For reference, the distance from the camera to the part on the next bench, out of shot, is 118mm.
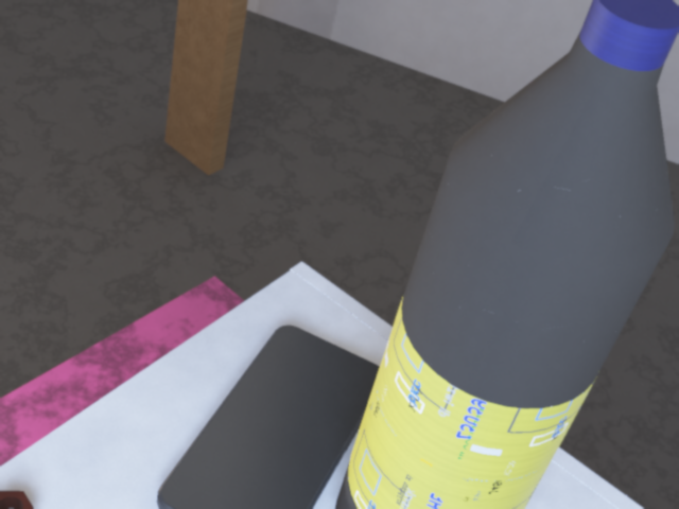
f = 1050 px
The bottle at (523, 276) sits 372mm from the camera.
